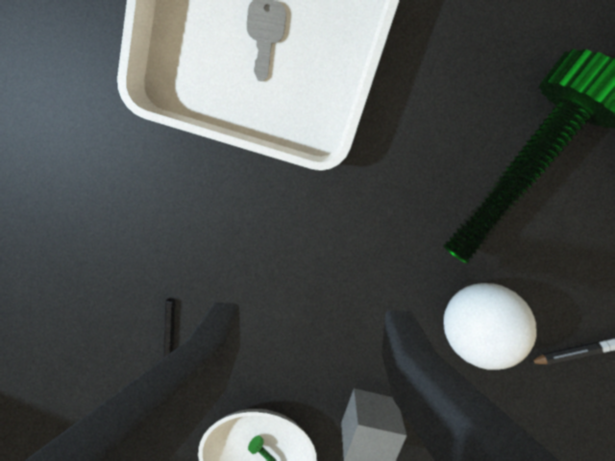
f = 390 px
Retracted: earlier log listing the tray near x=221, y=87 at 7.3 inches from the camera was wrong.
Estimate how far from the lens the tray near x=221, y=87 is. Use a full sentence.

In camera coordinates, the tray near x=221, y=87 has a depth of 9.6 inches.

